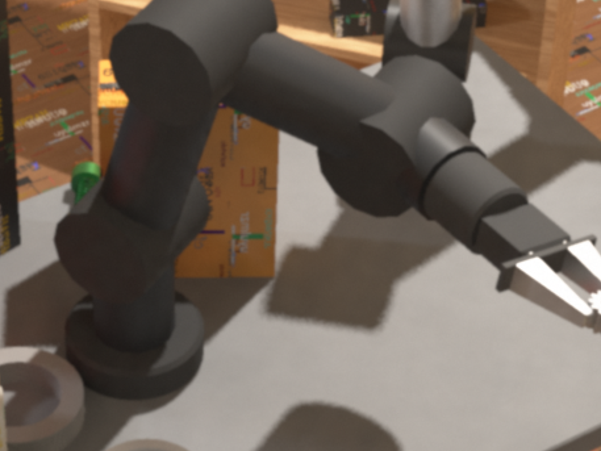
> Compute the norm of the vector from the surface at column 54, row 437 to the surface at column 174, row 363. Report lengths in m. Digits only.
0.12
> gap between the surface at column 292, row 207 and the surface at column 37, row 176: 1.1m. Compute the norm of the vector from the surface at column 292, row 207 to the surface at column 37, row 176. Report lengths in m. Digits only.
1.1
